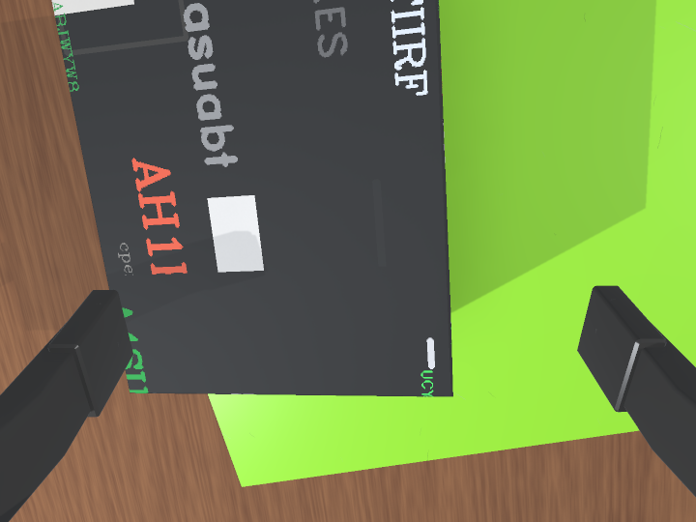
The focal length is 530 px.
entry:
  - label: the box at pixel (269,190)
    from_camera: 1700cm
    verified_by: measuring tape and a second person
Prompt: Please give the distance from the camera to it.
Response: That 1700cm doesn't fit this picture. I'd estimate 20.3cm.

